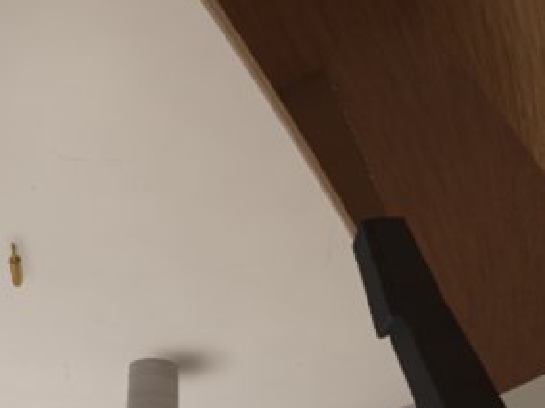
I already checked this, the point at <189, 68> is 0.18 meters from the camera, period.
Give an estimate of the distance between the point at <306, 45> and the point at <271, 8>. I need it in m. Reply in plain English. From the point at <306, 45> to the point at <271, 8> it is 0.105 meters.
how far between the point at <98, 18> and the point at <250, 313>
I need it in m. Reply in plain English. The segment joining the point at <98, 18> and the point at <250, 313> has a length of 0.211 meters.
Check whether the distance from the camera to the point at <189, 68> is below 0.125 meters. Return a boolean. false
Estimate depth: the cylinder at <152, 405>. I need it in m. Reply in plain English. Seen from the camera, the cylinder at <152, 405> lies at a depth of 0.319 meters.
